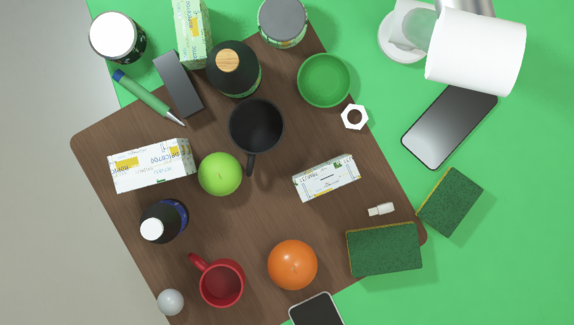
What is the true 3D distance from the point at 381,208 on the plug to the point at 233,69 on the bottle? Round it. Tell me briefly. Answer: Somewhere around 0.4 metres.
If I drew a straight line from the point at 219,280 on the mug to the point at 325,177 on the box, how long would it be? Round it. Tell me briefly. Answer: It comes to 0.3 metres.
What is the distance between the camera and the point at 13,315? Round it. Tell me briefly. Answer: Around 2.3 metres.
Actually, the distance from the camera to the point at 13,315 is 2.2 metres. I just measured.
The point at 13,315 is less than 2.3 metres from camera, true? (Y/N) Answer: Y
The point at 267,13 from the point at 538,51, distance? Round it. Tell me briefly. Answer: 0.4 metres
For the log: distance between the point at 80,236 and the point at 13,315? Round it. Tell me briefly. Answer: It comes to 0.2 metres.
